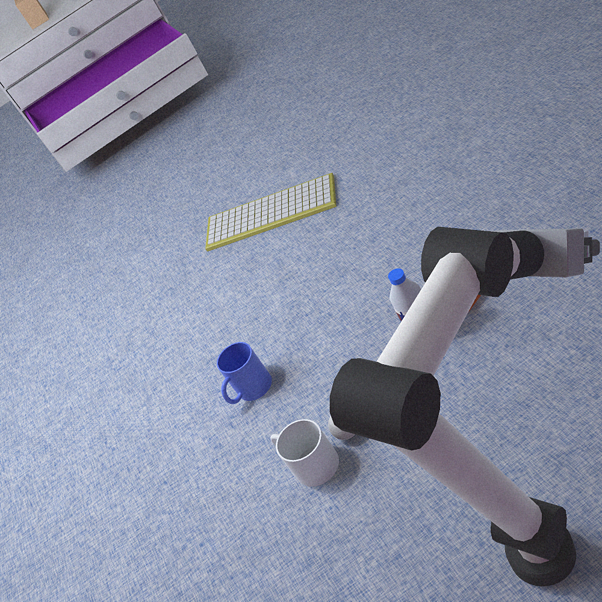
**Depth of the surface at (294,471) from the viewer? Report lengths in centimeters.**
144.7 centimeters.

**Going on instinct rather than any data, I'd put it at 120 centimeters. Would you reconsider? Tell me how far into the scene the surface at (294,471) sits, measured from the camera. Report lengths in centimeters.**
144.7 centimeters.

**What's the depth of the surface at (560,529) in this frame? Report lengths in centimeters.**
114.3 centimeters.

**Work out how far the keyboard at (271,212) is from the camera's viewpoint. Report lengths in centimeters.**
207 centimeters.

